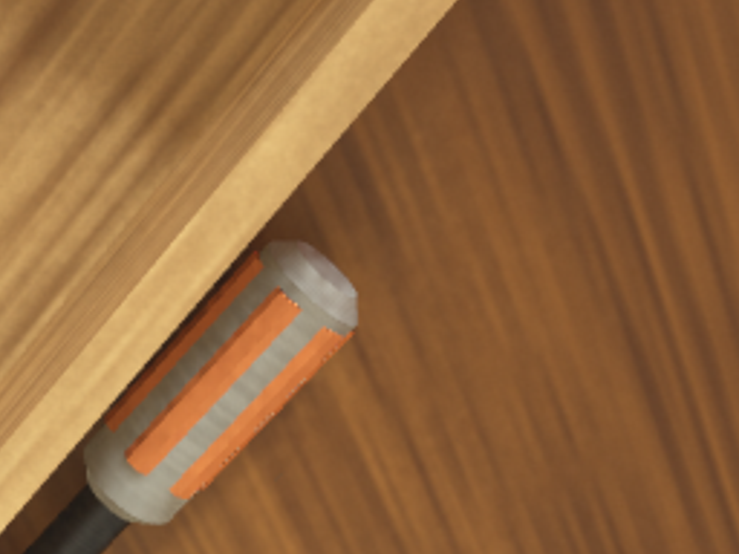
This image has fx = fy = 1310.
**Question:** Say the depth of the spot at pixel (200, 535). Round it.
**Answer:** Roughly 9 inches

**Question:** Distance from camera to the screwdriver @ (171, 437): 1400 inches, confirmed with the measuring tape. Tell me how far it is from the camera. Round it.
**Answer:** 1400 inches can't be right. It looks like about 8 inches.

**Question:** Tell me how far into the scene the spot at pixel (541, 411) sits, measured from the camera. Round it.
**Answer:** Roughly 9 inches

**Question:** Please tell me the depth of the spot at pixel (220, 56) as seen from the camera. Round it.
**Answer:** Roughly 8 inches

